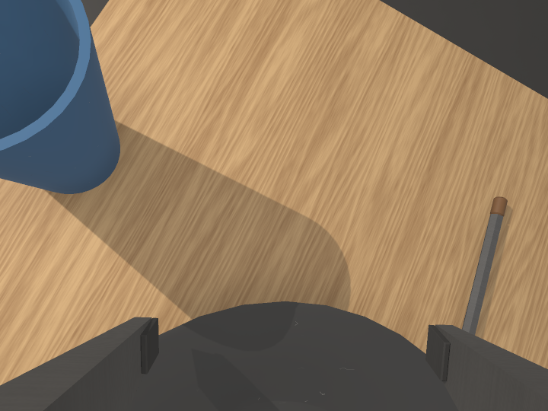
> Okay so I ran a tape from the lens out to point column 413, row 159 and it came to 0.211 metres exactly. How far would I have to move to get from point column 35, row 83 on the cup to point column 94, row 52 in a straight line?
I get 0.069 metres.
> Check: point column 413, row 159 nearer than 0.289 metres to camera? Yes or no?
Yes.
